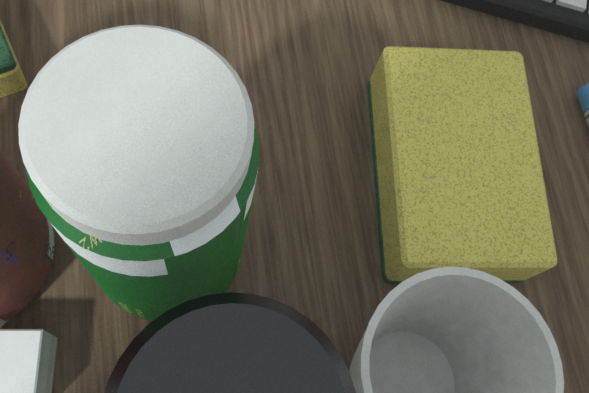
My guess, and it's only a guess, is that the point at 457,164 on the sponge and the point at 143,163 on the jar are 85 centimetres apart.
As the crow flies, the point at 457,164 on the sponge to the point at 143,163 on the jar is 17 centimetres.
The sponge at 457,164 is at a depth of 30 centimetres.
